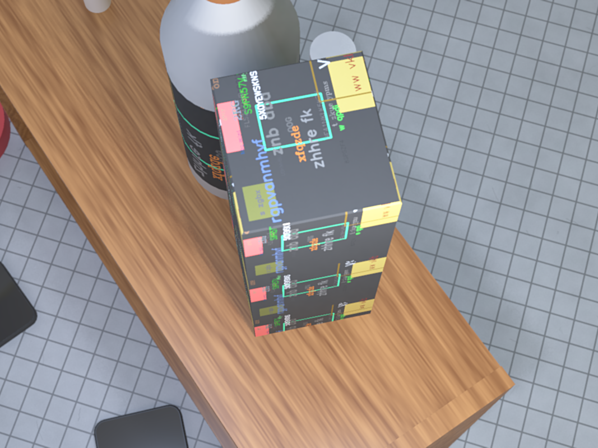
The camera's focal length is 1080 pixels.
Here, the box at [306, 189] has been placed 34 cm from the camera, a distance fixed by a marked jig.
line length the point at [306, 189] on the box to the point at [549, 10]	49.7 cm
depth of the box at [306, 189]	34 cm
